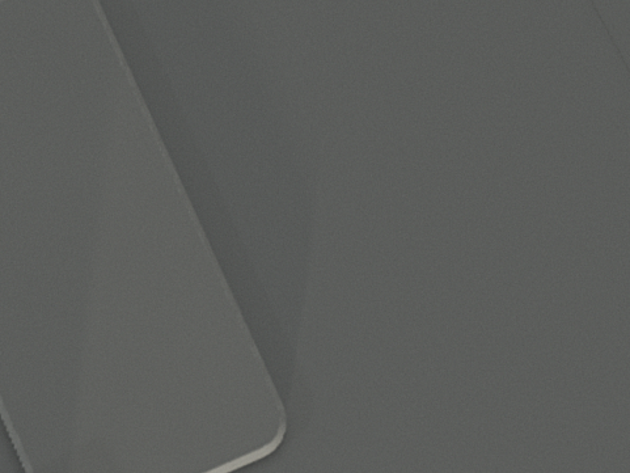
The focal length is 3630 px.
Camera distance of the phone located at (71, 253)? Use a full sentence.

The distance from the camera to the phone located at (71, 253) is 1062 millimeters.

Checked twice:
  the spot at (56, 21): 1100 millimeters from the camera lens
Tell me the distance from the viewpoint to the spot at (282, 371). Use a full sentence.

Seen from the camera, the spot at (282, 371) lies at a depth of 1087 millimeters.

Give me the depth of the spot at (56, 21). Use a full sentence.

Along the camera's viewing axis, the spot at (56, 21) is 1100 millimeters out.

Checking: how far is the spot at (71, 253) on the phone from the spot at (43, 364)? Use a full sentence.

In the real scene, the spot at (71, 253) on the phone and the spot at (43, 364) are separated by 35 millimeters, point to point.

